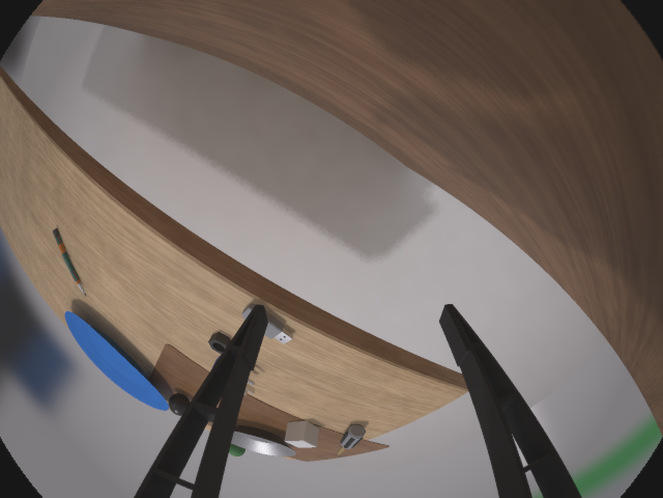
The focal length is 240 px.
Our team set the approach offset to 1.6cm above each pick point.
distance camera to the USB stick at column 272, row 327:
17cm
